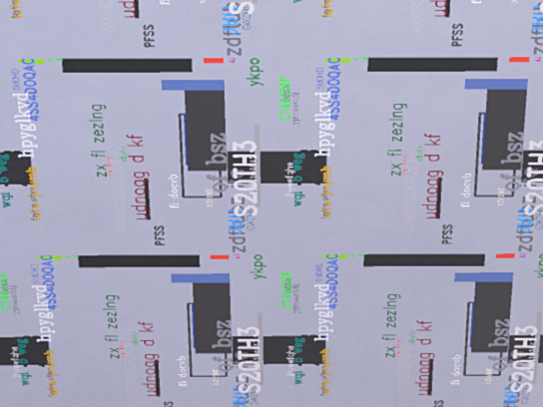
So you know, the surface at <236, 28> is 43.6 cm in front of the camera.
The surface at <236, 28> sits 43.6 cm from the camera.
